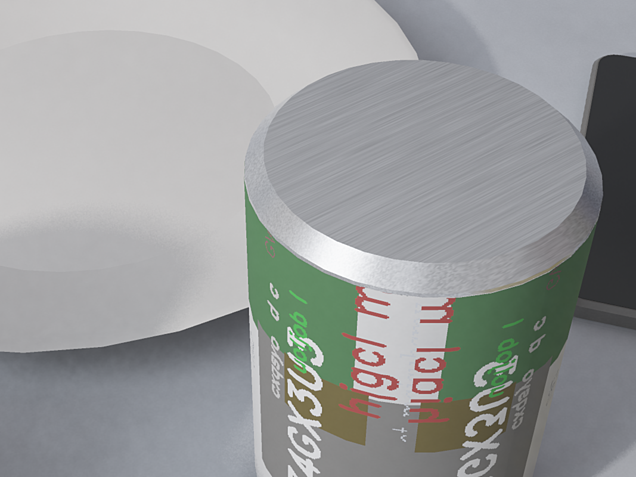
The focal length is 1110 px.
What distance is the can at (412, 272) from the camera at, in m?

0.205 m

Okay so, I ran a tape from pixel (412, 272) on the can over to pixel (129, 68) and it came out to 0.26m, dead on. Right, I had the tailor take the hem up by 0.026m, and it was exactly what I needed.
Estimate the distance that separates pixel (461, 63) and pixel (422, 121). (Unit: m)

0.221 m

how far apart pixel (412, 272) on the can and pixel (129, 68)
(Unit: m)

0.26 m

